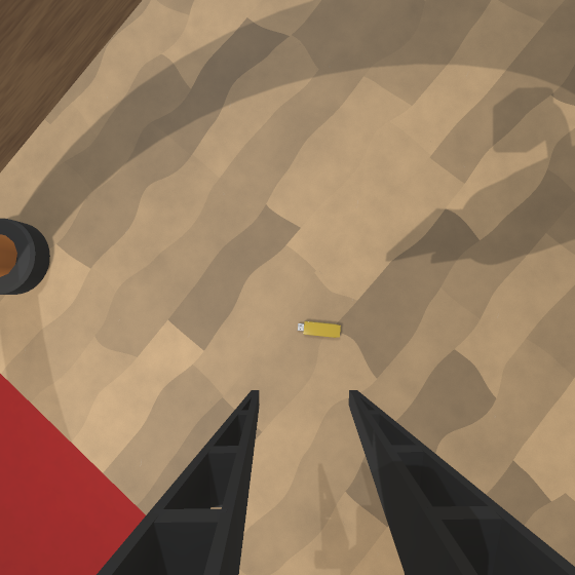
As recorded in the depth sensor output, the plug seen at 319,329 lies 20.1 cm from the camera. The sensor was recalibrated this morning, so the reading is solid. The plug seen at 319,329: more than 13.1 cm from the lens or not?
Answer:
yep
